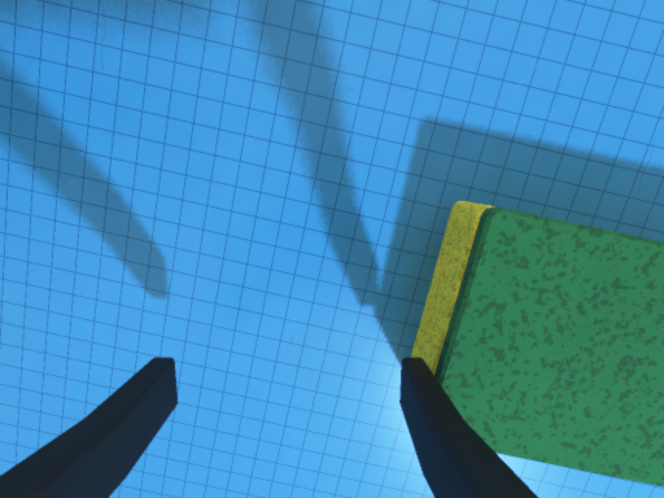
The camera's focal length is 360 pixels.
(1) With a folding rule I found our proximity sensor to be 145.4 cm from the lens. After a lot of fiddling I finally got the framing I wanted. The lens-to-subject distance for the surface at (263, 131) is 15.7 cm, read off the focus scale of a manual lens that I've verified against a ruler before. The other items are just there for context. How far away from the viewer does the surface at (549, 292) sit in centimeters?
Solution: 12.4 cm
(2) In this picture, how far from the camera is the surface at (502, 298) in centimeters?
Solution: 12.4 cm
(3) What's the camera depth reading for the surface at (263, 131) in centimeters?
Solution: 15.7 cm
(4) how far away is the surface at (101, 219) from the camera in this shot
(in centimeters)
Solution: 16.6 cm
